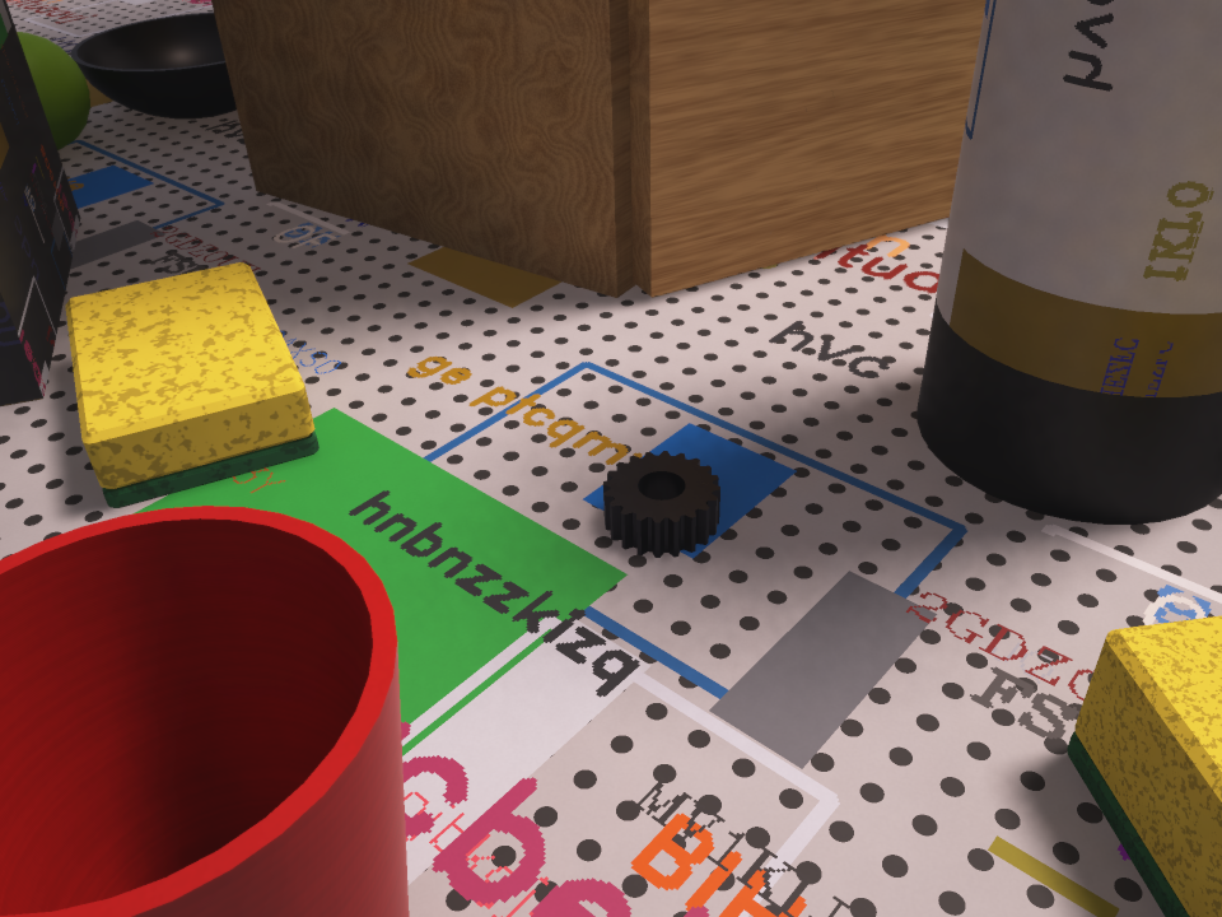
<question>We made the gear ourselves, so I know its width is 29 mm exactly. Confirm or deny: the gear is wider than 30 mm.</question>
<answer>no</answer>
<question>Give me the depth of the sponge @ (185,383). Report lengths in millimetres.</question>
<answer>292</answer>
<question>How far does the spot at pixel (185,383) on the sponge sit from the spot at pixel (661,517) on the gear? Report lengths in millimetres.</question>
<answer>138</answer>
